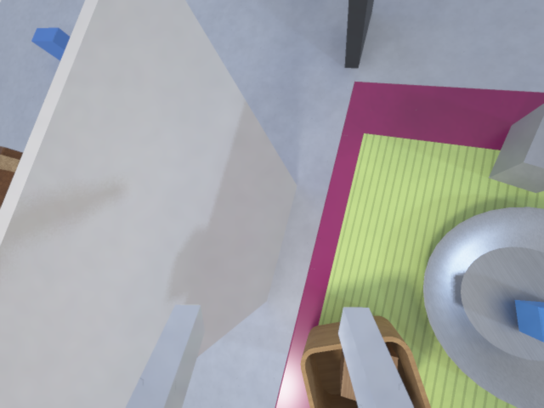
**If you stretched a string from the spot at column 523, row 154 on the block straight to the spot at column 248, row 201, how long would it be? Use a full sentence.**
Measured point to point, the spot at column 523, row 154 on the block and the spot at column 248, row 201 are 58.4cm apart.

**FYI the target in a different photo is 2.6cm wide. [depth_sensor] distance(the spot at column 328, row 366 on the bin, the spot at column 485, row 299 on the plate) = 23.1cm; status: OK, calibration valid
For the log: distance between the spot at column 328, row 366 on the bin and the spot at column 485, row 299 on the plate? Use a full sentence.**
From the spot at column 328, row 366 on the bin to the spot at column 485, row 299 on the plate it is 23.1cm.

